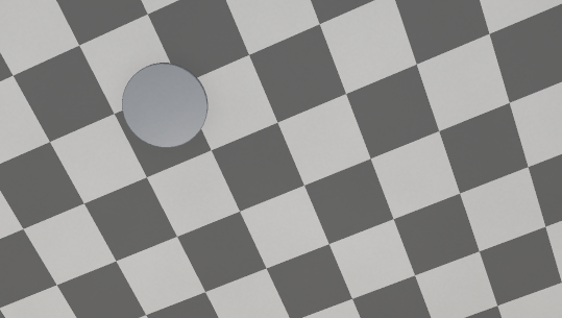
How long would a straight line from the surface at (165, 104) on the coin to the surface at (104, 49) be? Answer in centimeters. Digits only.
2

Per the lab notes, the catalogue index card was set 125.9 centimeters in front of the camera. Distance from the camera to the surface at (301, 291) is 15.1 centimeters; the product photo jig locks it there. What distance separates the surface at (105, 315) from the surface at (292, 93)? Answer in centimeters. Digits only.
8.3

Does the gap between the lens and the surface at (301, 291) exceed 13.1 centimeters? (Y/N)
Y

